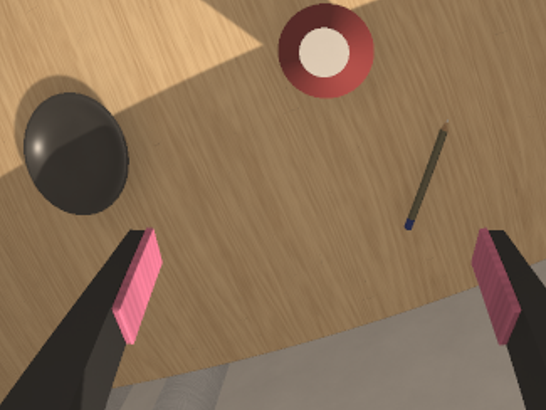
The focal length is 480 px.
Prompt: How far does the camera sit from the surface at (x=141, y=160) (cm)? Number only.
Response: 47.3

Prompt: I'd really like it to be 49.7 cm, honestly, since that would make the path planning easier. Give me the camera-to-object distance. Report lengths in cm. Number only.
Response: 47.3

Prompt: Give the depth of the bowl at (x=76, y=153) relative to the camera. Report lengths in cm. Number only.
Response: 47.6

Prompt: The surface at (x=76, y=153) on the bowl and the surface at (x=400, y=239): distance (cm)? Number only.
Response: 34.9

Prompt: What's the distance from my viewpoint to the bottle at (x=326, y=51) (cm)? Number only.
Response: 27.2

